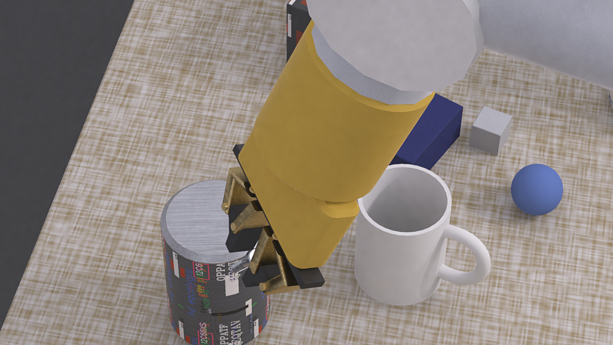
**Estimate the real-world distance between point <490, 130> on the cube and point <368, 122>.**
18.2 inches

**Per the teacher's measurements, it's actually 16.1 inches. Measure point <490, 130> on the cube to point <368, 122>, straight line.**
16.1 inches

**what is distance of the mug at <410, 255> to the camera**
38.7 inches

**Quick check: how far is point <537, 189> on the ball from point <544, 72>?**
5.8 inches

